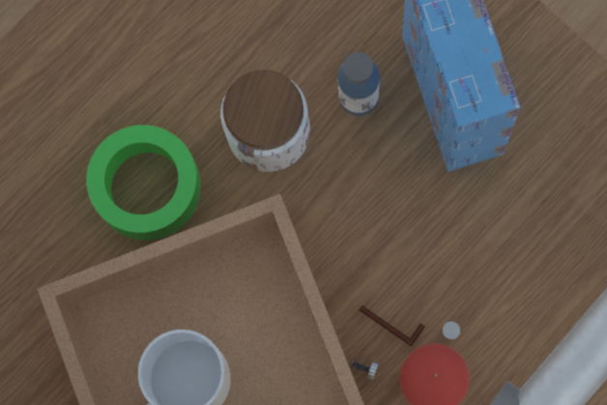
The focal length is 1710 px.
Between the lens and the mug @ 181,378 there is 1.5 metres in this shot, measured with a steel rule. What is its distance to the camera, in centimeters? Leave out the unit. 150
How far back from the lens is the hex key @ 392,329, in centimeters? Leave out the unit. 150
